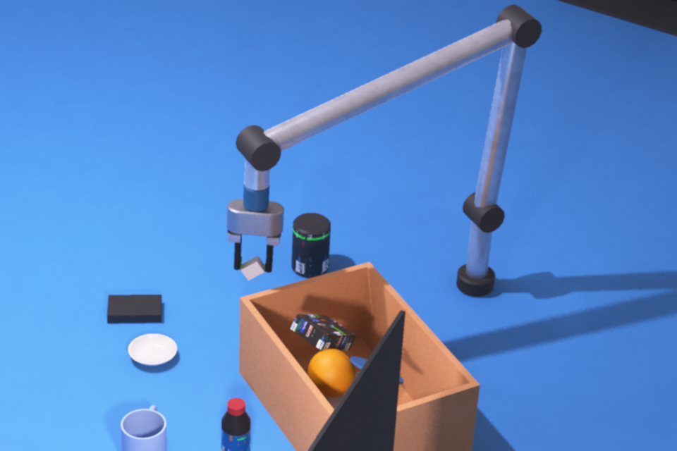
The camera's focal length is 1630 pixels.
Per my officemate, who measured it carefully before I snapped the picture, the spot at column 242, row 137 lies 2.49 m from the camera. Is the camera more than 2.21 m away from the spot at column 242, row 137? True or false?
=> True.
